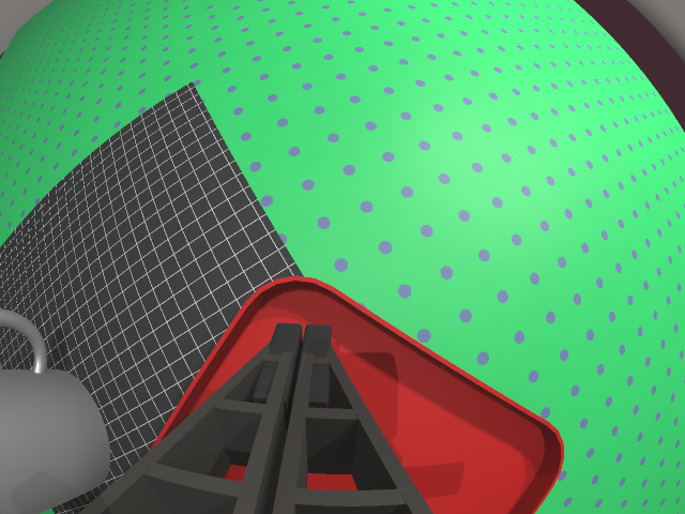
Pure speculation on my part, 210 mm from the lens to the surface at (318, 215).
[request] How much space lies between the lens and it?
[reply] 176 mm.
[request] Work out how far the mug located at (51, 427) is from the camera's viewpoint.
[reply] 101 mm.
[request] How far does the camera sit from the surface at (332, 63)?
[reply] 208 mm.
